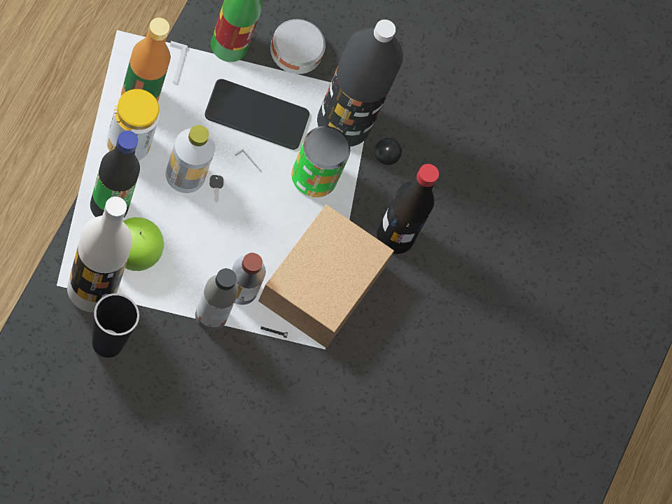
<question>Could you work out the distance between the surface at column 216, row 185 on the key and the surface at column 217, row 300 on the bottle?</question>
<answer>It's about 0.26 m.</answer>
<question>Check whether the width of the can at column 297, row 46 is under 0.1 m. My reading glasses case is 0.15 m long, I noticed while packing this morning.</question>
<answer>Yes</answer>
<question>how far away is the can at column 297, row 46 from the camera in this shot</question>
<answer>That's 4.26 m.</answer>
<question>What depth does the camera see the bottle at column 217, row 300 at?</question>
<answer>3.97 m, roughly.</answer>
